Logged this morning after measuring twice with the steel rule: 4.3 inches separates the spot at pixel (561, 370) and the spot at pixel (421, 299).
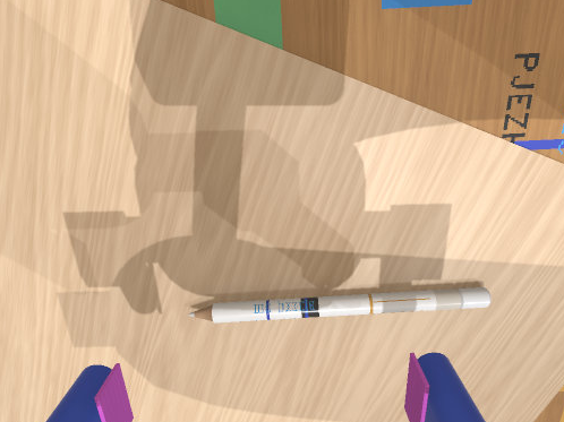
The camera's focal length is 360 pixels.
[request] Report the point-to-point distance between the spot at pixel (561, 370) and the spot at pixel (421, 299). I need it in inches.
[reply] 4.3 inches
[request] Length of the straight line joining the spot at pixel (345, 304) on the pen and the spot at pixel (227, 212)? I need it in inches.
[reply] 3.1 inches
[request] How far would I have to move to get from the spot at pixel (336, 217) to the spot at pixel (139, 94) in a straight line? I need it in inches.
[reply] 4.2 inches
